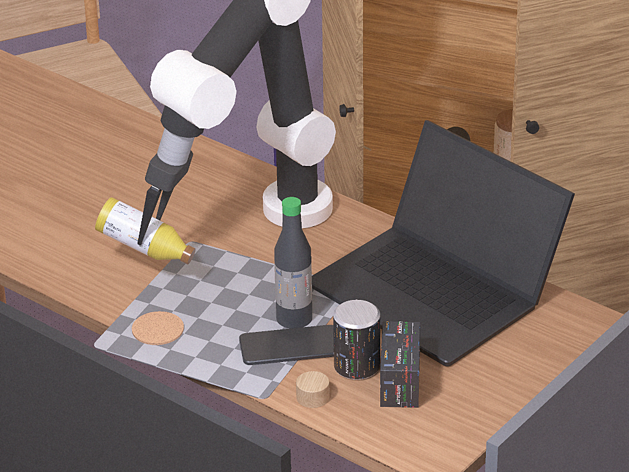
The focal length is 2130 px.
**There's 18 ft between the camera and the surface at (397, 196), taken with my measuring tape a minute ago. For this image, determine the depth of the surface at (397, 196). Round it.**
18 ft

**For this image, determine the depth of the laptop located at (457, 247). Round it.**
13 ft

